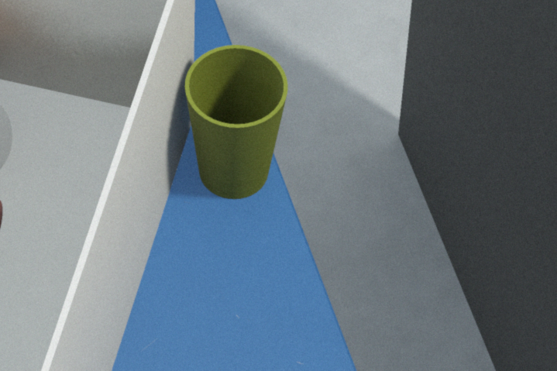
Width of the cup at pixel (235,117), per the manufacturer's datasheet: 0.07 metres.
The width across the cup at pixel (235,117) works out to 0.07 metres.
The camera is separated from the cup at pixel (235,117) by 2.44 metres.
